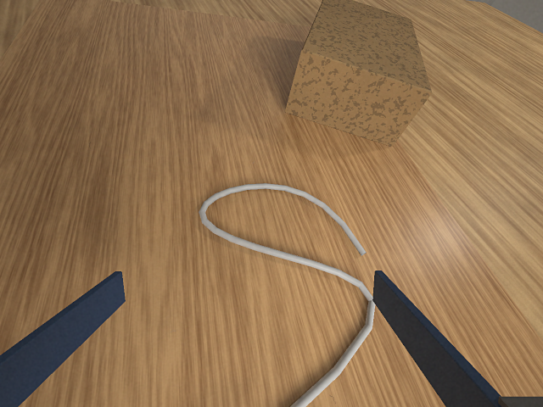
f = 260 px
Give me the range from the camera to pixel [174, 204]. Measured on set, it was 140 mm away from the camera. 140 mm
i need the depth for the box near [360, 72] 173 mm
